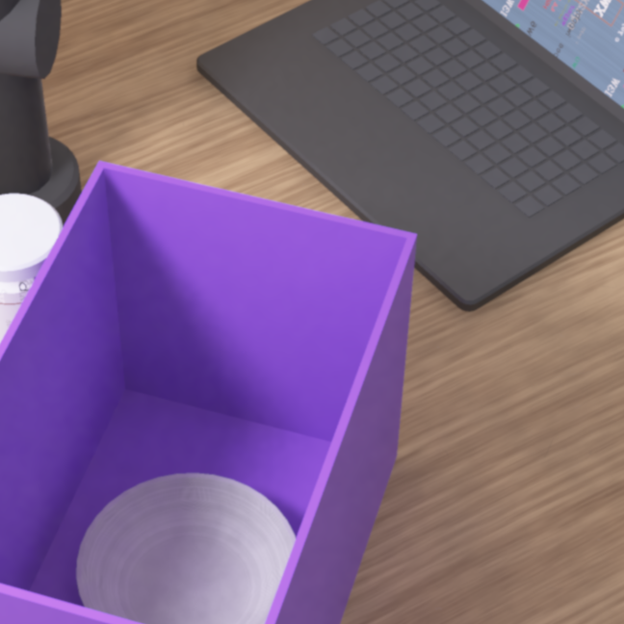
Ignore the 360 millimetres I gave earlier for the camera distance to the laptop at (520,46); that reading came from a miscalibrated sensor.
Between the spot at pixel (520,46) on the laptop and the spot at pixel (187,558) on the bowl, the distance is 557 millimetres.
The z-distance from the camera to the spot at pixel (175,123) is 1433 millimetres.
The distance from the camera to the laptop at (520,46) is 1483 millimetres.
